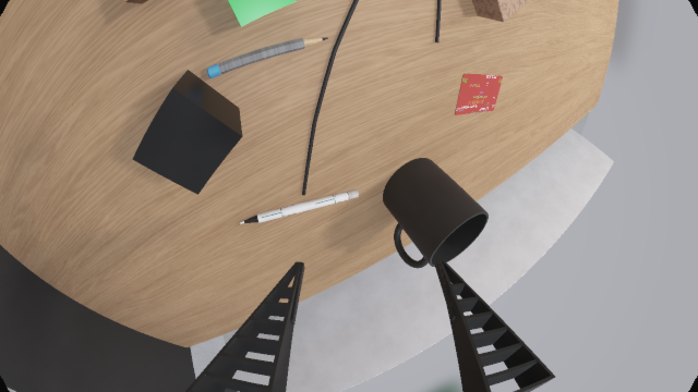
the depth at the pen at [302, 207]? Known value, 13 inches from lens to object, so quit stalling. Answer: Based on your figure, 13 inches.
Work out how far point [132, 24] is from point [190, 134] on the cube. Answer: Straight line: 5.1 inches.
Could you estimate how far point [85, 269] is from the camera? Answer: Depth: 8.5 inches.
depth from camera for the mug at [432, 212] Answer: The camera is 12.5 inches from the mug at [432, 212].
